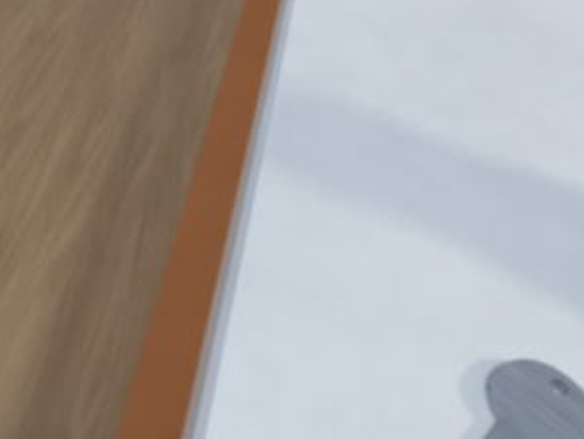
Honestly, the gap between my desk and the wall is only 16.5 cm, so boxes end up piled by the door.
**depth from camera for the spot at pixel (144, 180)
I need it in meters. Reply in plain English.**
The depth is 1.519 meters.

